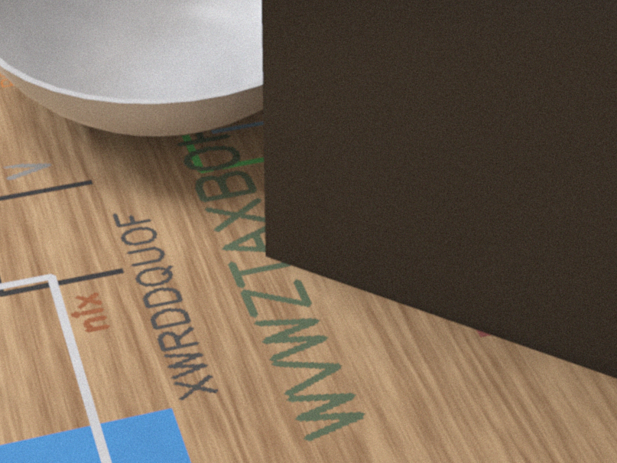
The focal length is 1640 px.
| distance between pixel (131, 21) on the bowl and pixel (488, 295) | 0.262 m |
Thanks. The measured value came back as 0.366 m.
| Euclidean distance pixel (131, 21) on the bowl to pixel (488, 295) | 0.366 m |
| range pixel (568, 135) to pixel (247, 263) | 0.219 m |
